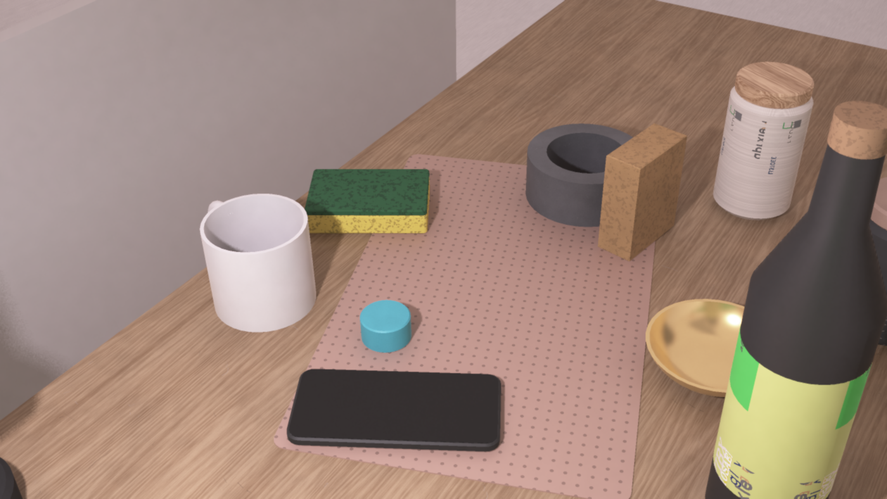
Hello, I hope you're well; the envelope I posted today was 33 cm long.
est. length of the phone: 16 cm
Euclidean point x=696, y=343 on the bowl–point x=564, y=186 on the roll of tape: 20 cm
